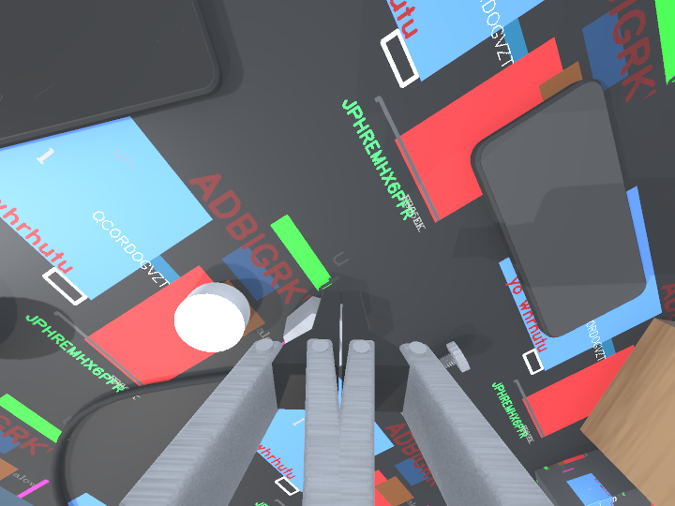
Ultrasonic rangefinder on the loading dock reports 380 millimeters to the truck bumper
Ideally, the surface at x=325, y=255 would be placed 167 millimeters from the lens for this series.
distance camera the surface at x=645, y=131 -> 150 millimeters
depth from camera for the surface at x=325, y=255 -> 160 millimeters
